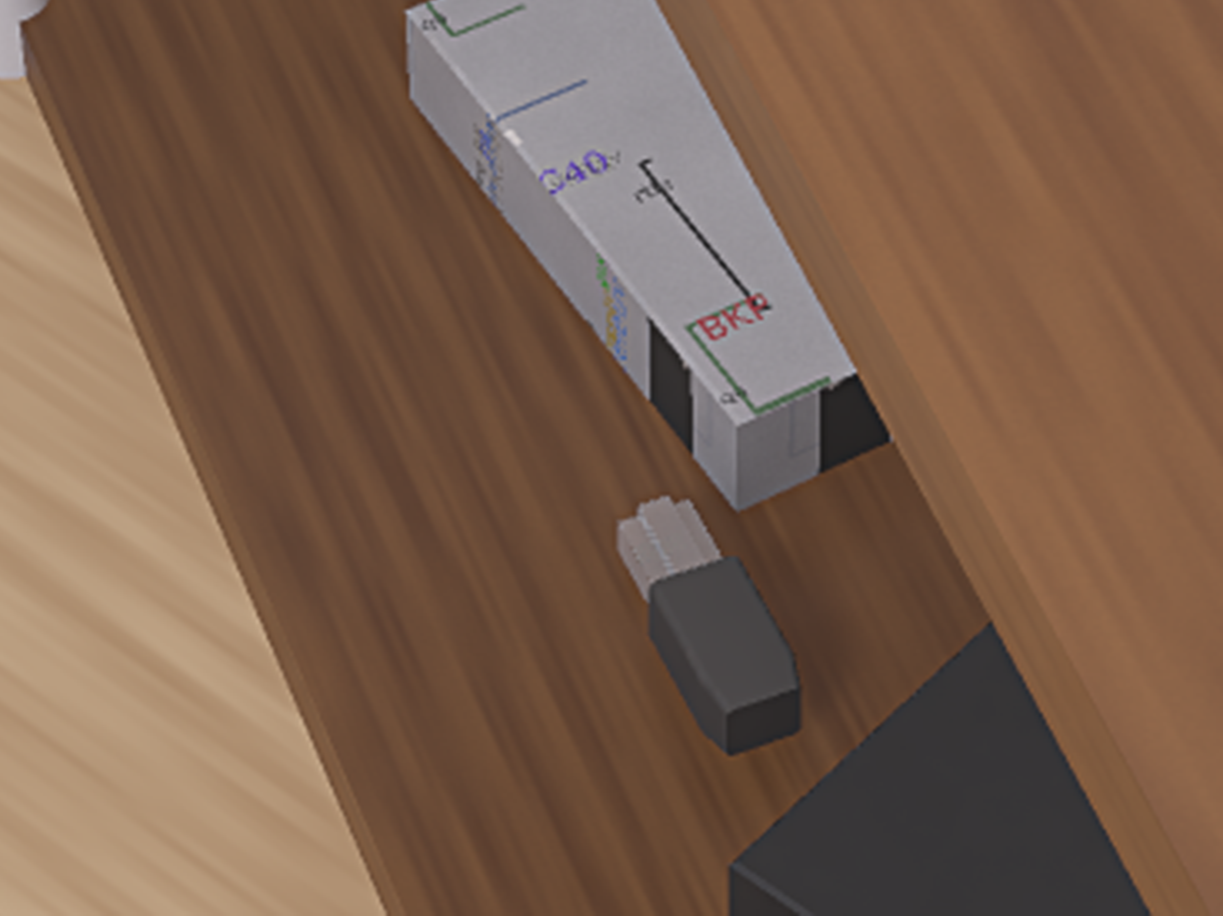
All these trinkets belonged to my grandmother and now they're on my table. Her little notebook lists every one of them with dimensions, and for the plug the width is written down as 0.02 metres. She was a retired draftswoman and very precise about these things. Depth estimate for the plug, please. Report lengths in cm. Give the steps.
Real span: about 2.0 cm (as stated)
Edges: (658, 652), (760, 597)
Apparent span = sqrt((760 - 658)^2 + (652 - 597)^2) = 116 px
Focal length: about 5870 px
Depth = focal length * real span / apparent span = 5870 * 2.0 / 116 = 101.2 cm
